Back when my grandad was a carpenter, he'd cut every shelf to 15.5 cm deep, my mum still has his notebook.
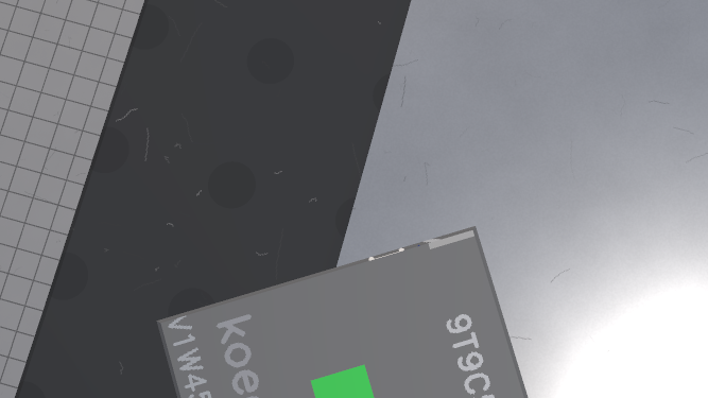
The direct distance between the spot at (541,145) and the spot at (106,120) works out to 15.4 cm.
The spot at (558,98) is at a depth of 50.9 cm.
